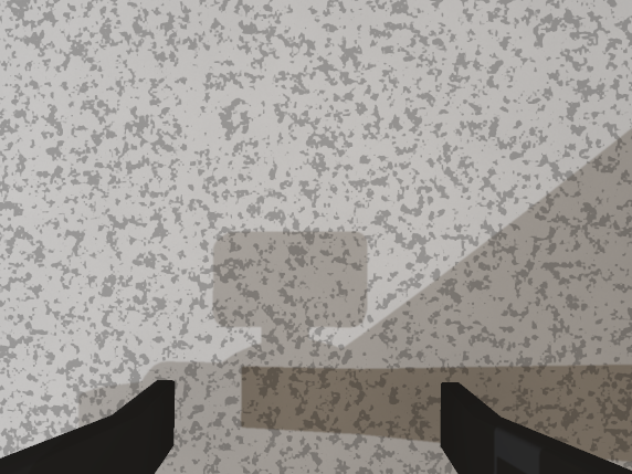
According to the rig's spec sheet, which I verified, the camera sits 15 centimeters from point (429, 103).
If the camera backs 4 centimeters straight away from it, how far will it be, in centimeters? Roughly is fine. Going by the figure you gave, it's 19 centimeters.
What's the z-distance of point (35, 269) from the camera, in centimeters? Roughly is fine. Depth: 16 centimeters.
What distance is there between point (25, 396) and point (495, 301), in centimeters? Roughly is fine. I get 18 centimeters.
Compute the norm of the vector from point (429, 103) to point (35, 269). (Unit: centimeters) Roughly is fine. 16 centimeters
